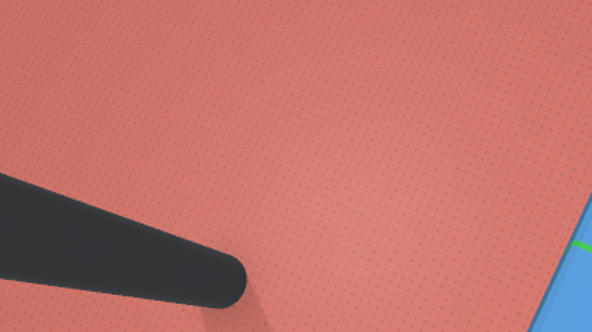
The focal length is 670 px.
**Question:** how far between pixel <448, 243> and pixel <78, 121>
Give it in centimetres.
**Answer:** That's roughly 70.1 centimetres.

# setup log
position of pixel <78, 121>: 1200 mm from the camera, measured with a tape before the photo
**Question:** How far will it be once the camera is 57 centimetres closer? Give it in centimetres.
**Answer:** Going by the figure you gave, it's 63 centimetres.

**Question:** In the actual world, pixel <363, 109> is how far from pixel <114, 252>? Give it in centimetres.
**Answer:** It comes to 50.7 centimetres.

